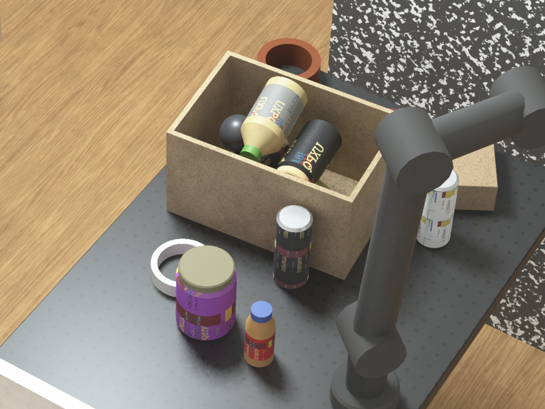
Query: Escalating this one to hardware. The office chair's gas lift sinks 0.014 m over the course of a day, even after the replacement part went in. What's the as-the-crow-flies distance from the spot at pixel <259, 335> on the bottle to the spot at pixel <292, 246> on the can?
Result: Approx. 0.15 m
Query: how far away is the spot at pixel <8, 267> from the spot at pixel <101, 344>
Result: Approx. 1.07 m
